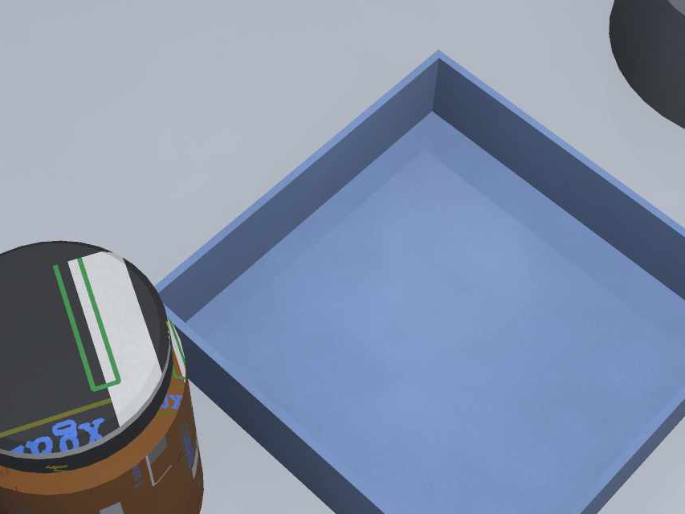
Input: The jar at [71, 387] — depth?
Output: 31 cm
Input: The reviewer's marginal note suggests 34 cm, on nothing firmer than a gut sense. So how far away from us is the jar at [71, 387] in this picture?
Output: 31 cm
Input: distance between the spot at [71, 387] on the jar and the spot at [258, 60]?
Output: 20.5 cm
